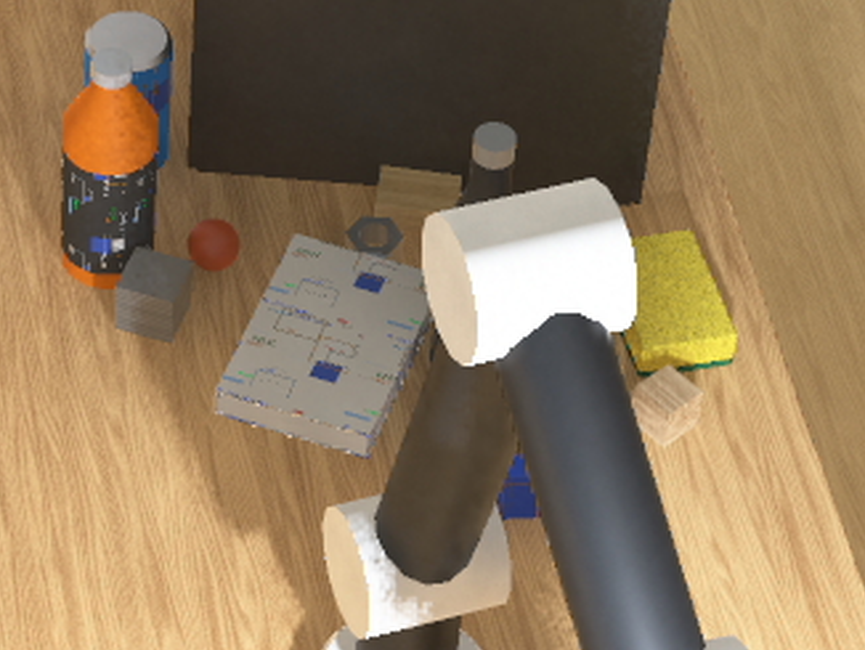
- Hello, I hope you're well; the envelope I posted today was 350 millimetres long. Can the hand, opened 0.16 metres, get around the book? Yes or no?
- yes
